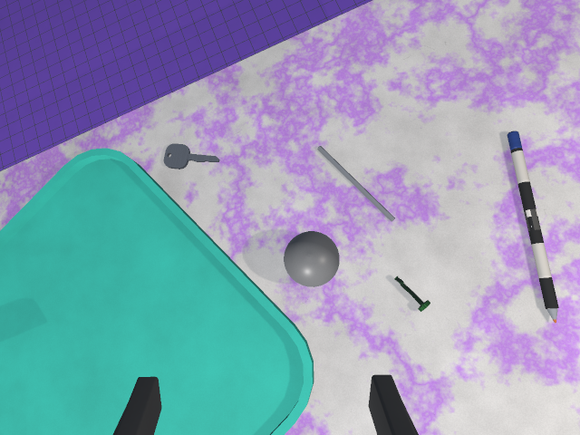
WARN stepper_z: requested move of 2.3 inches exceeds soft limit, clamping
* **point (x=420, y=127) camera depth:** 13 inches
